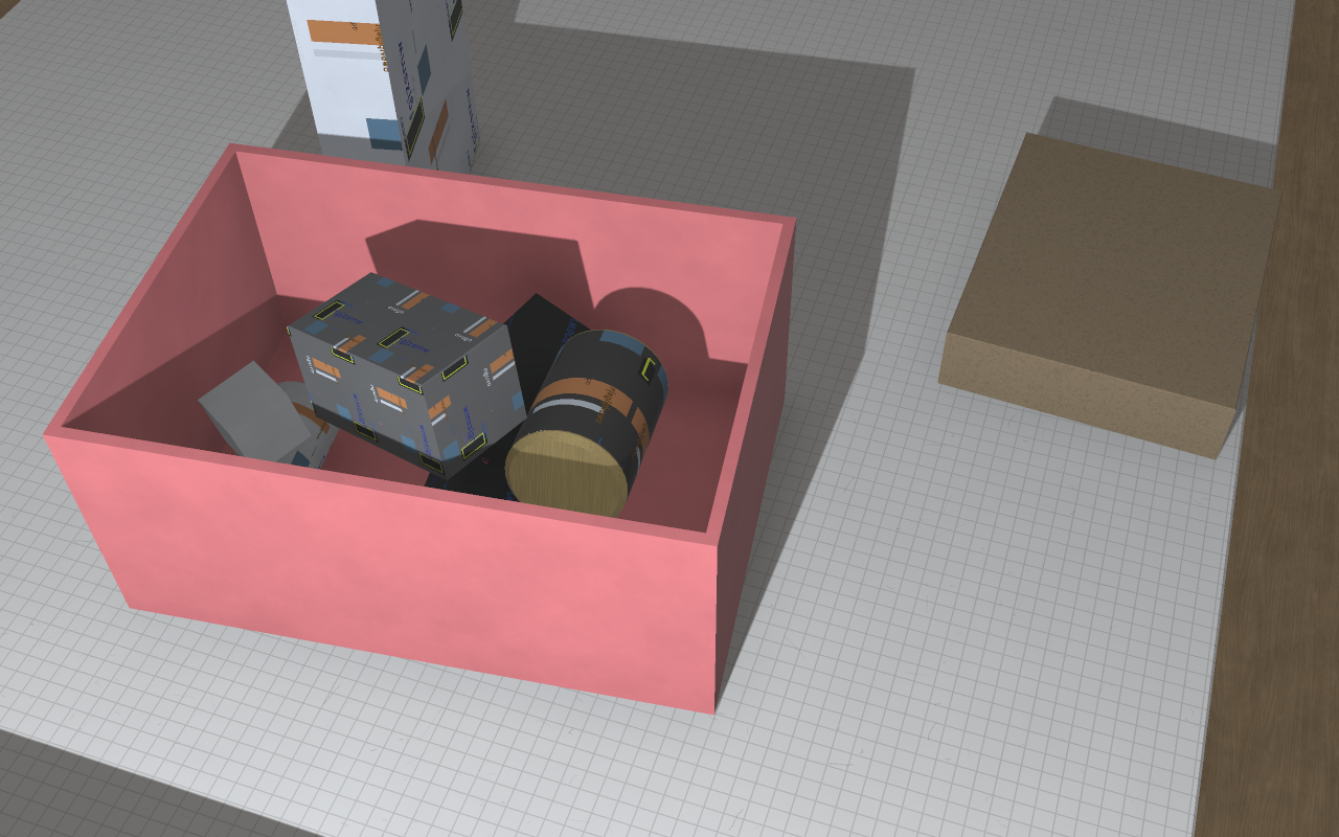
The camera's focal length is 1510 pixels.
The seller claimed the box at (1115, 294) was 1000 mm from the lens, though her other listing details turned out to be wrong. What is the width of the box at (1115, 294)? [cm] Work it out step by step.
Distance from the camera ≈ 106.3 cm
Edges: (975, 262), (1254, 326)
Size in the image = sqrt((1254 - 975)^2 + (326 - 262)^2) = 286 px
True size = distance from the camera * size in the image / focal length = 106.3 * 286 / 1510 = 20.1 cm
